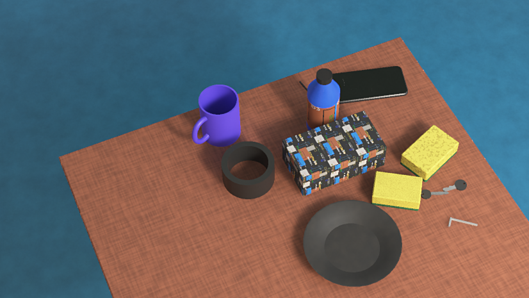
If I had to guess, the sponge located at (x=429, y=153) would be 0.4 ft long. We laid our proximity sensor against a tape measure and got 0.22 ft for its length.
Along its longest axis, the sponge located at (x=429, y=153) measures 0.3 ft.
